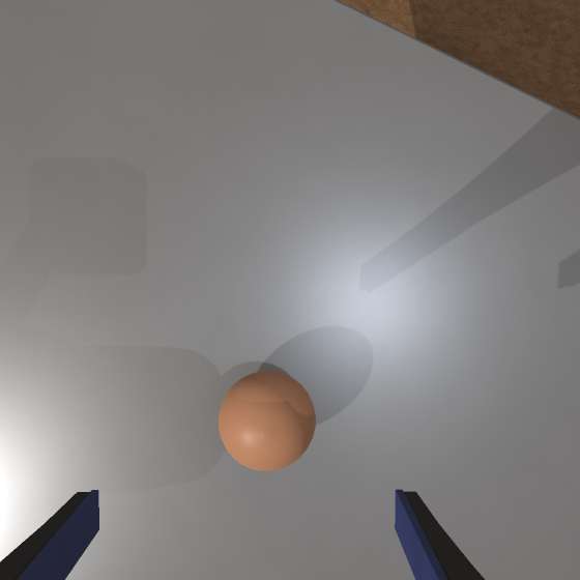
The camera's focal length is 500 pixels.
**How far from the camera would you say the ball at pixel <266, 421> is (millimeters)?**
About 187 mm

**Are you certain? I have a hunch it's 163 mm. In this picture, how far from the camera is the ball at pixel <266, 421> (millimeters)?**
About 187 mm

